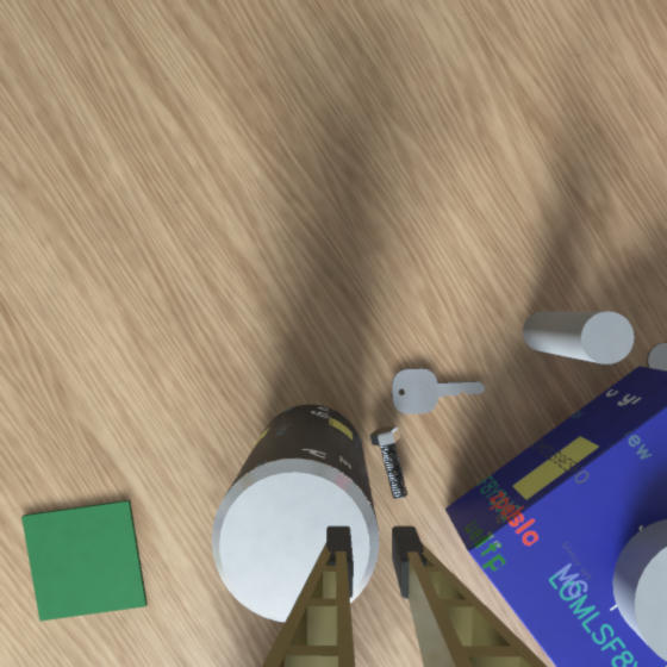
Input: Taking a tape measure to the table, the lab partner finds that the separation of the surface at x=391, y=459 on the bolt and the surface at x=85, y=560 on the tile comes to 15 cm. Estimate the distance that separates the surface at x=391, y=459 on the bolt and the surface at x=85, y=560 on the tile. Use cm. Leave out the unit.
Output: 15
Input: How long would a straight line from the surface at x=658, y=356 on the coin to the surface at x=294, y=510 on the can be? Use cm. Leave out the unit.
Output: 18.5
